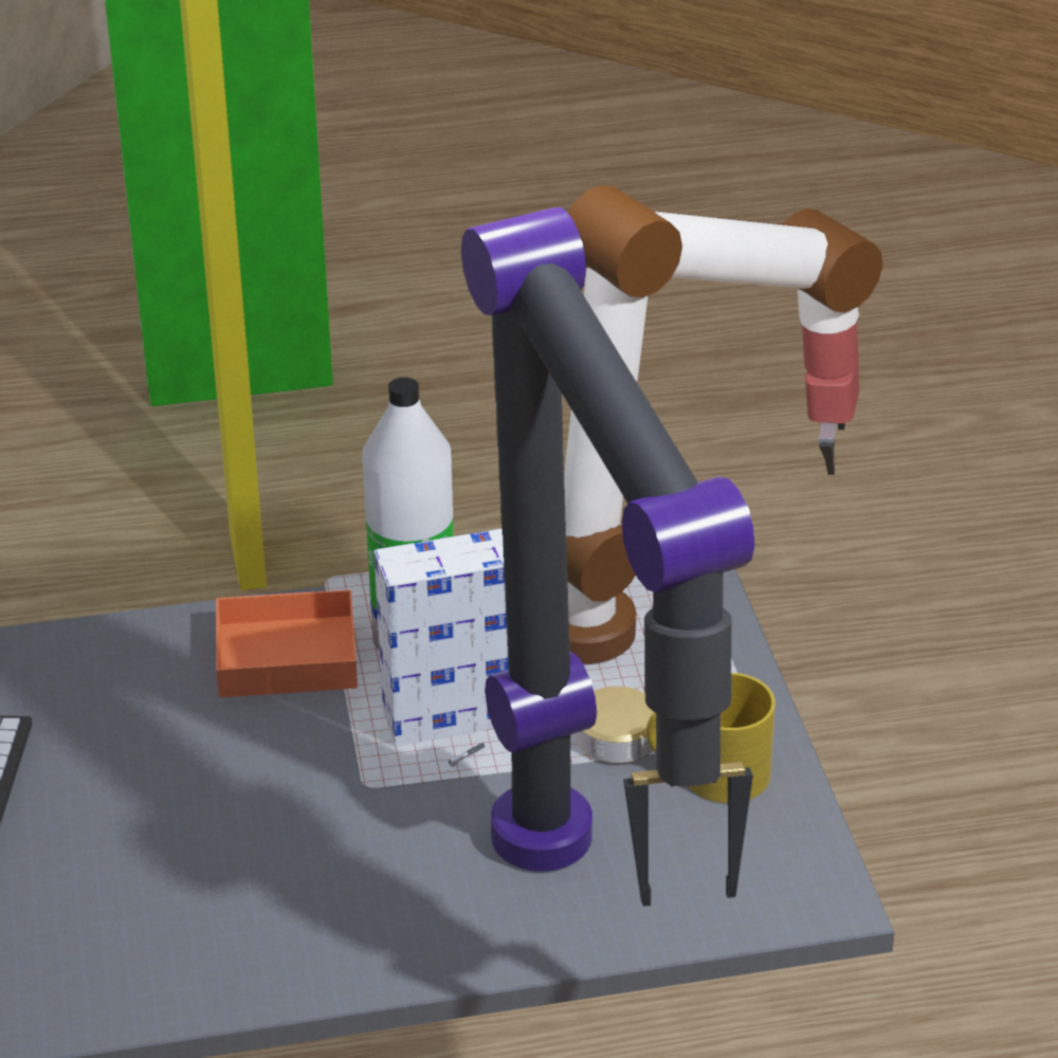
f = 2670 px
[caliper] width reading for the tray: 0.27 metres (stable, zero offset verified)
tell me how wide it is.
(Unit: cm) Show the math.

True span ≈ 27.0 cm (as stated)
So the width is 27.0 cm.
